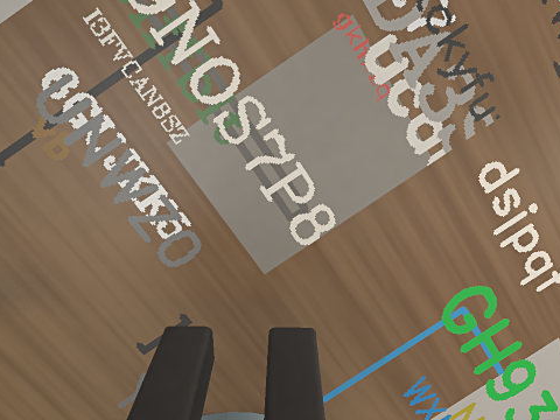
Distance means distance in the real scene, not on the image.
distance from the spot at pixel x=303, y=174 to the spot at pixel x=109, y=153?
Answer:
2.7 inches
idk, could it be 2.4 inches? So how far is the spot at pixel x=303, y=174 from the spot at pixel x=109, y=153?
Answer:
2.7 inches
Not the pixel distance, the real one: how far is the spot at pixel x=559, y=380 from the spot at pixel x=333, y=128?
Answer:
6.1 inches
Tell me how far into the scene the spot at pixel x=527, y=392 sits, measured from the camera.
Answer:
6.3 inches
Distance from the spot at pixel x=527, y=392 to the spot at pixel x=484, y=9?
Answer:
6.4 inches
